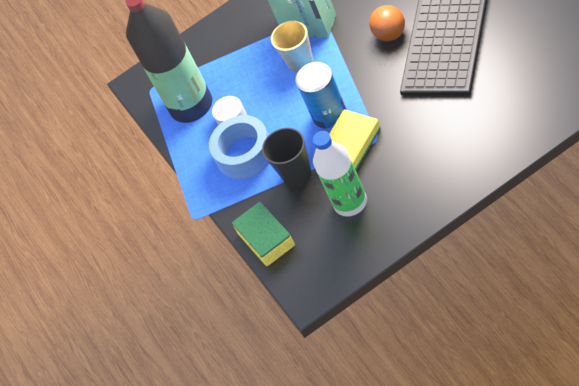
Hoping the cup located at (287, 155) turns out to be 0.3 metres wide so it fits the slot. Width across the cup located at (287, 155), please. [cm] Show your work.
Distance ≈ 280.5 cm
Endpoints: (268, 162), (307, 152)
Apparent span = √((307 − 268)² + (162 − 152)²) = 40 px
Focal length ≈ 1600 px
True span = distance × apparent span ÷ focal length = 280.5 × 40 ÷ 1600 = 7.0 cm
